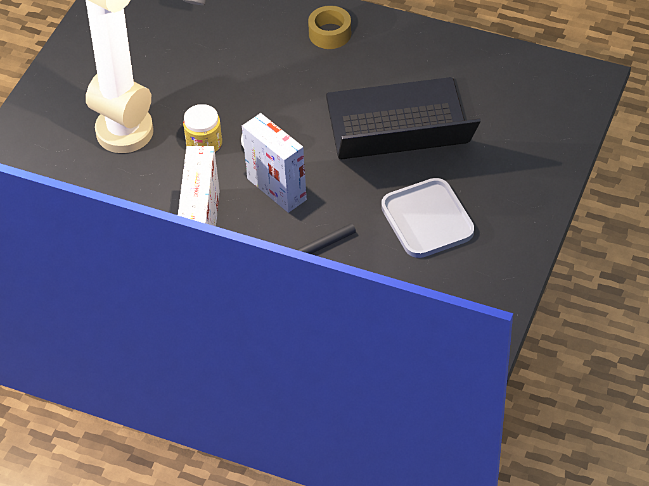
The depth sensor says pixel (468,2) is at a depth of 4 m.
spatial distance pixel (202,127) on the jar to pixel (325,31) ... 0.36 m
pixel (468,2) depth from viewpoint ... 4 m
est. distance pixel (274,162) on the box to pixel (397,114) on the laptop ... 0.32 m
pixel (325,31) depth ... 3.21 m
